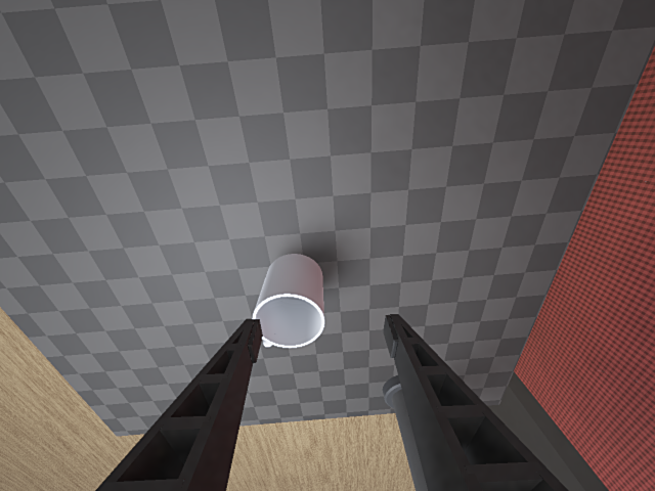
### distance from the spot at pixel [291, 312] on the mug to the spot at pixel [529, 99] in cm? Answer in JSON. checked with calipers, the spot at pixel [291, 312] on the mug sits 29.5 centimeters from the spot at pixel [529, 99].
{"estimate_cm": 29.5}

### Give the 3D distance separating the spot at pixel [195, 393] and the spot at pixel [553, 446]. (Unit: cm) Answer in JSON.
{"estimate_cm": 127.6}

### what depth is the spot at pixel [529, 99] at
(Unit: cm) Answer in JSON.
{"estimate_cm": 20.1}

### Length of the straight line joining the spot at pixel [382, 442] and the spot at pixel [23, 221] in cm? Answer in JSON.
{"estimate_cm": 200.1}

